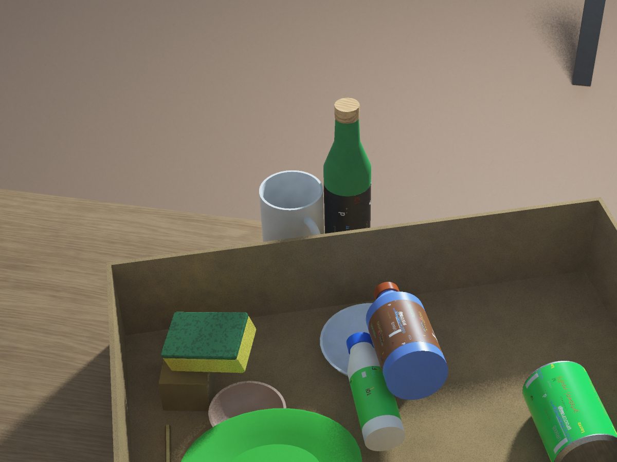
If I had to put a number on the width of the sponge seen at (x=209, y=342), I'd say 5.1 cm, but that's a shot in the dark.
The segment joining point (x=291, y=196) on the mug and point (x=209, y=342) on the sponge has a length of 29.7 cm.
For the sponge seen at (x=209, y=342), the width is 6.6 cm.
